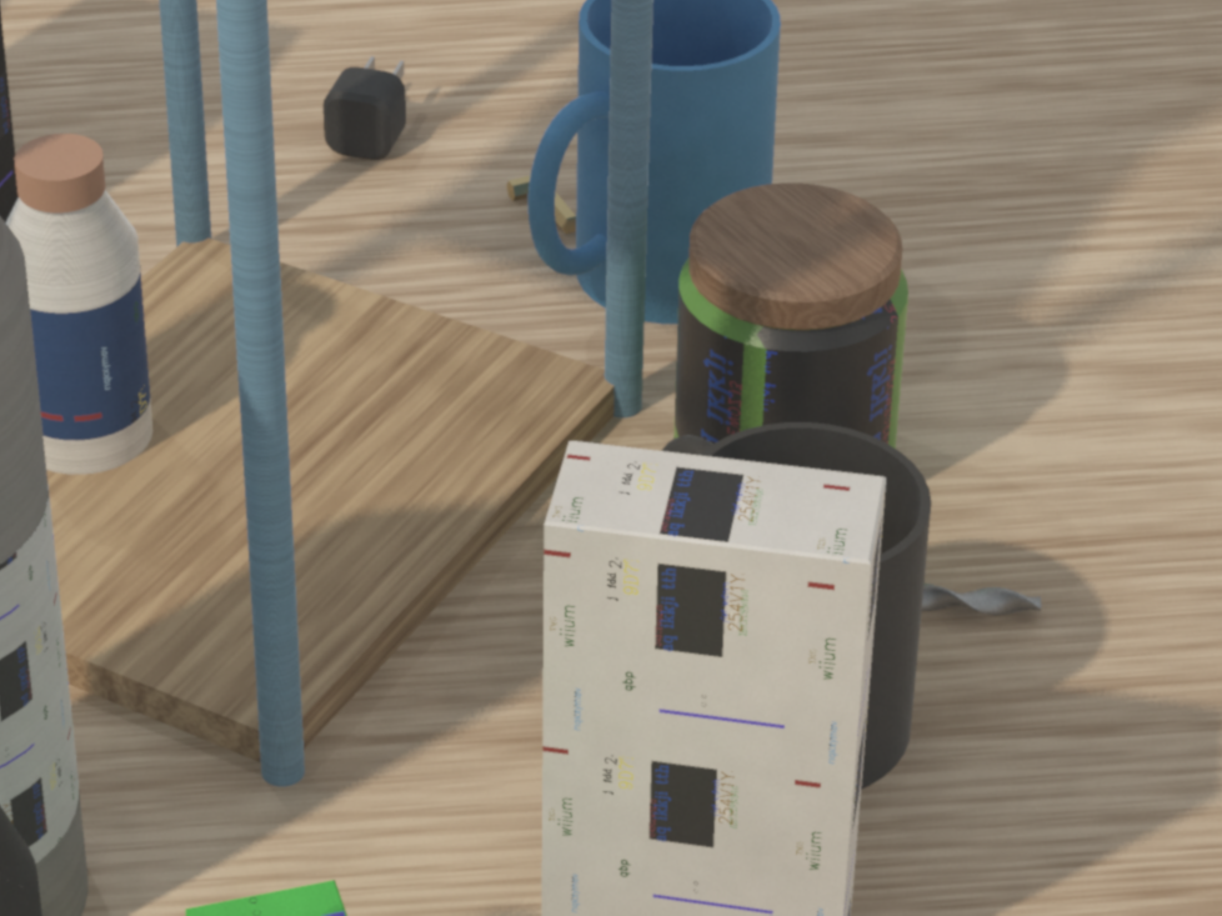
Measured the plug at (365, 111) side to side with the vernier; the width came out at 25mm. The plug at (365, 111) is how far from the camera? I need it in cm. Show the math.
Actual size = 2.5 cm, as given
Opposite edges: (324, 108), (405, 108)
Size in the image = 405 - 324 = 81 px
Focal length ≈ 3460 px
Depth = focal length · actual size / size in the image = 3460 · 2.5 / 81 = 106.8 cm
